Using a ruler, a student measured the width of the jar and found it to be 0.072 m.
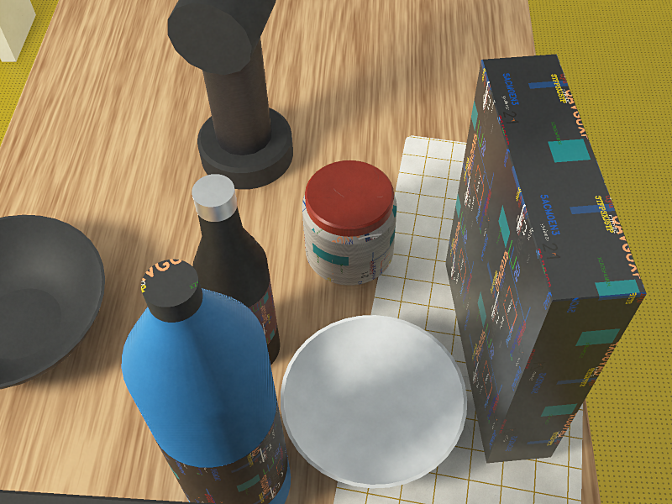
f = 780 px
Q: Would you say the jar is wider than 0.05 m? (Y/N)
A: Y
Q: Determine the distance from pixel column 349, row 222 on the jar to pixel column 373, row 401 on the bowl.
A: ~0.138 m
